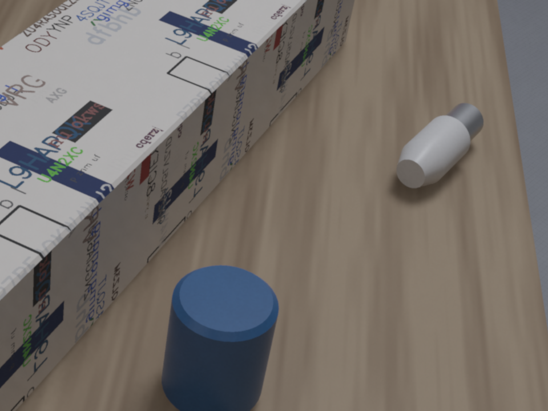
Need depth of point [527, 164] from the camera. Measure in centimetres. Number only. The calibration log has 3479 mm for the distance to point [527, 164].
347.9
